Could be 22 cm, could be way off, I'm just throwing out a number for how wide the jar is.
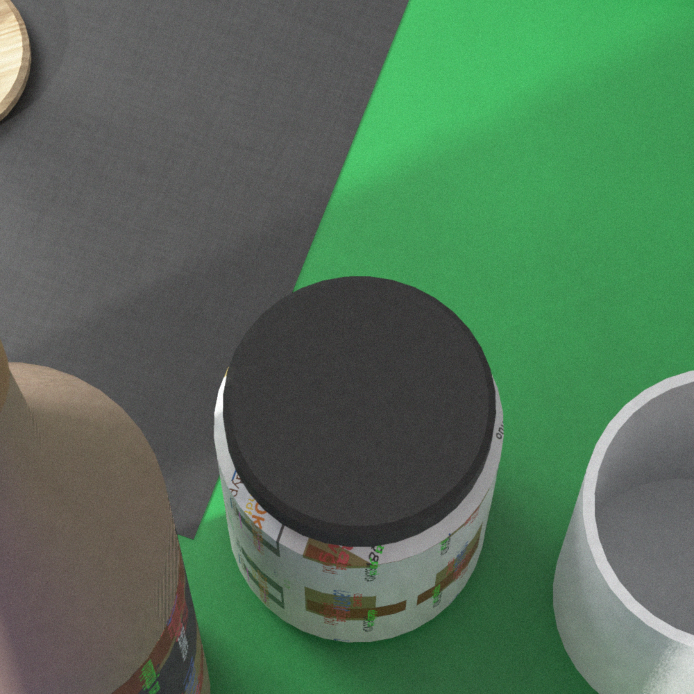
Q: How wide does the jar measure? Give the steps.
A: Depth ≈ 65.2 cm
Edges: (217, 459), (500, 459)
Size in the image = 500 - 217 = 283 px
Focal length ≈ 2500 px
Real size = depth * size in the image / focal length = 65.2 * 283 / 2500 = 7.4 cm
